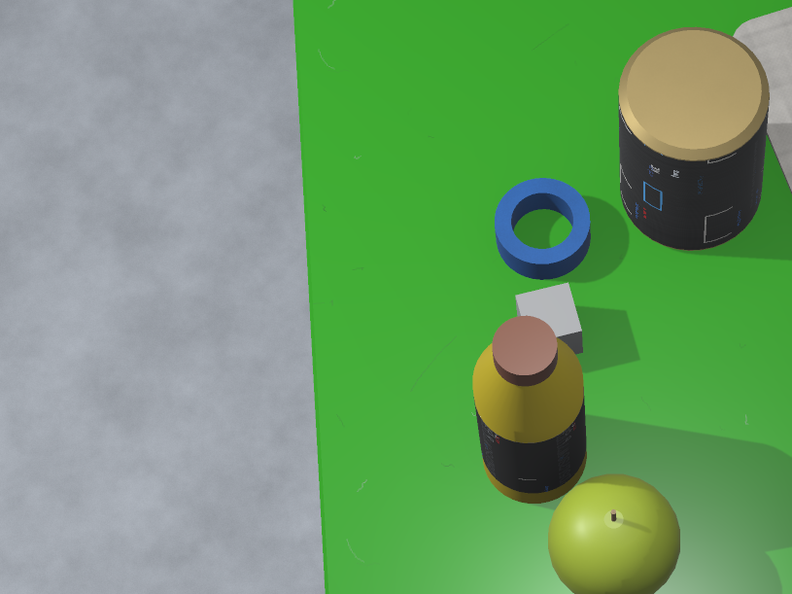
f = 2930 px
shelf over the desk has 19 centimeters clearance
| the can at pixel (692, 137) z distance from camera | 142 centimeters. |
